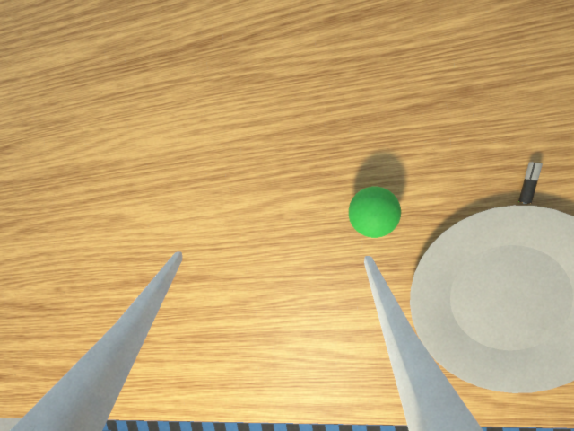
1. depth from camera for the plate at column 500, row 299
~48.9 cm
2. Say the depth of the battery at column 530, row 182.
~44.9 cm
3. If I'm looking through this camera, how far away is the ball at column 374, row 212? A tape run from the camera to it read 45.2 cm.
45.2 cm
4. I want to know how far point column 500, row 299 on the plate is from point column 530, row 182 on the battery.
~16.2 cm
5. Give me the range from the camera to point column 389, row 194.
~46.4 cm
